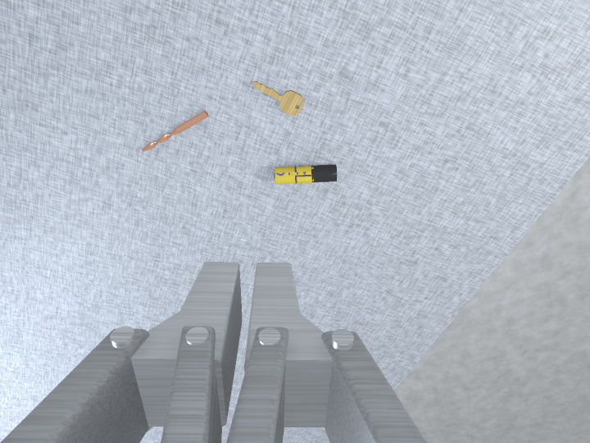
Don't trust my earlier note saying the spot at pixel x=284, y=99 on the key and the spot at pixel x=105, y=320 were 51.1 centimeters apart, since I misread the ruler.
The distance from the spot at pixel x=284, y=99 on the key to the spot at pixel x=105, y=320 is 39.6 centimeters.
